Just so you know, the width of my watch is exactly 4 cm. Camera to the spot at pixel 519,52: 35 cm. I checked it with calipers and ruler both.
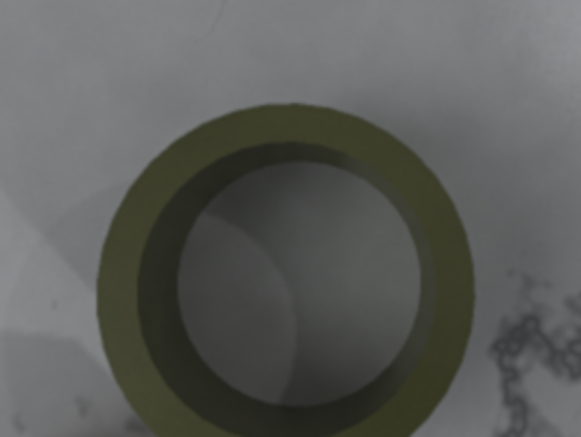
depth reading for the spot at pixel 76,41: 37 cm.
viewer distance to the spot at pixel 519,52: 35 cm.
